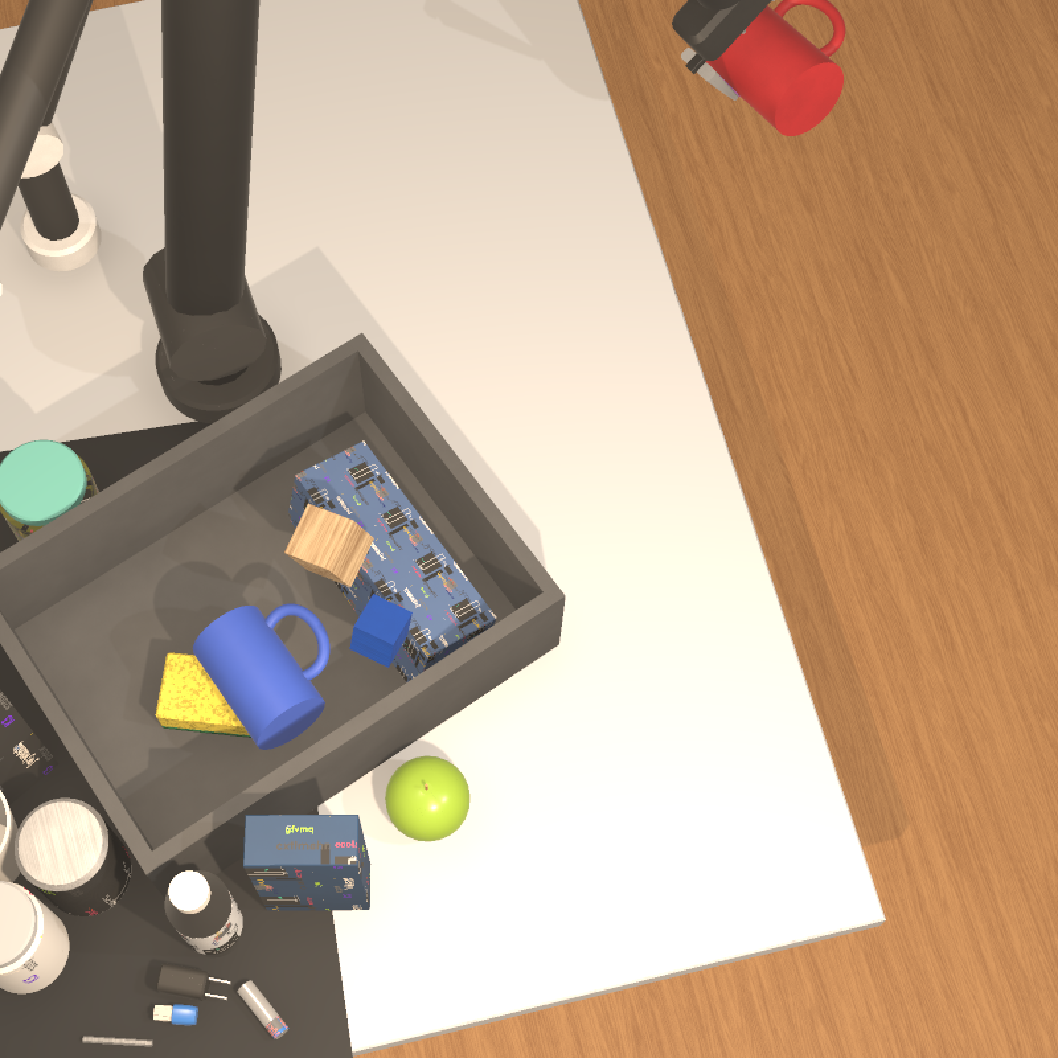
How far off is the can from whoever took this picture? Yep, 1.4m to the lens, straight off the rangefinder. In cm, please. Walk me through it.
Distance from the camera ≈ 140.0 cm (from the question)
There's nothing to calculate: the depth is 140.0 cm.
